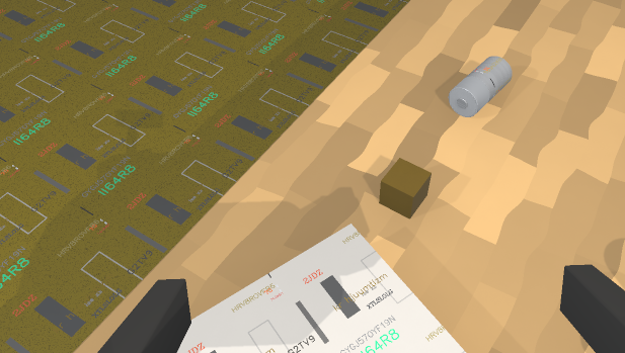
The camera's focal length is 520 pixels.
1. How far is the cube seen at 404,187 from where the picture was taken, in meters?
0.328 m
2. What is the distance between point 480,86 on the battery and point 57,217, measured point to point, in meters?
1.141 m
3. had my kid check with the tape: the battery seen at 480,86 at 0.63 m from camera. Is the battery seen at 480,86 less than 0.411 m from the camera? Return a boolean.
false
